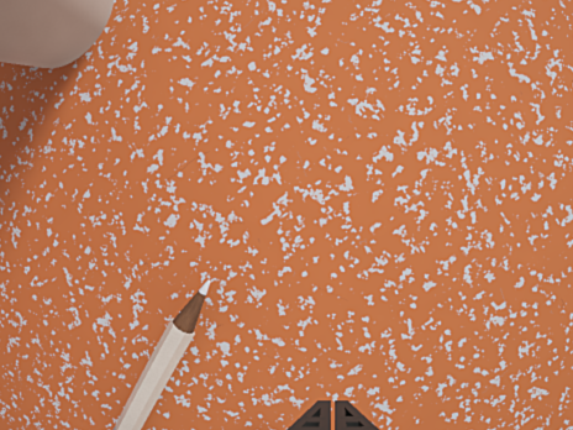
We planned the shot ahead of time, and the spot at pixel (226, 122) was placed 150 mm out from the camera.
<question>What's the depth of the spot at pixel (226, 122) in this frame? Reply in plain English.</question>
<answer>150 mm from the camera.</answer>
